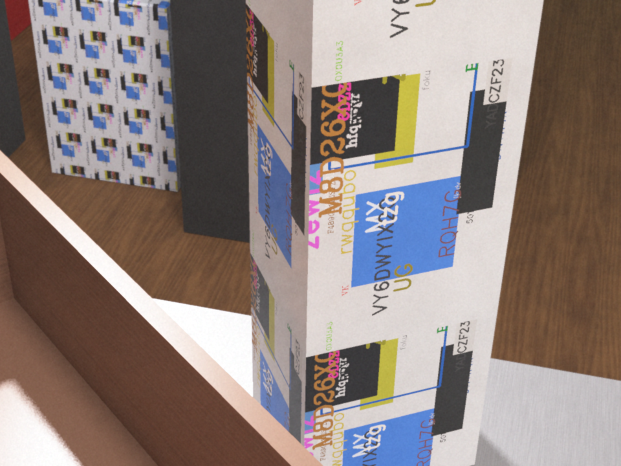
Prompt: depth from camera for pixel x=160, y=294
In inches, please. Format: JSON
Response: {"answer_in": 79.3}

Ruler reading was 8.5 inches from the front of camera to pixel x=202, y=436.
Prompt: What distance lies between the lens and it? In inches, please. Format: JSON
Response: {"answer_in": 8.5}

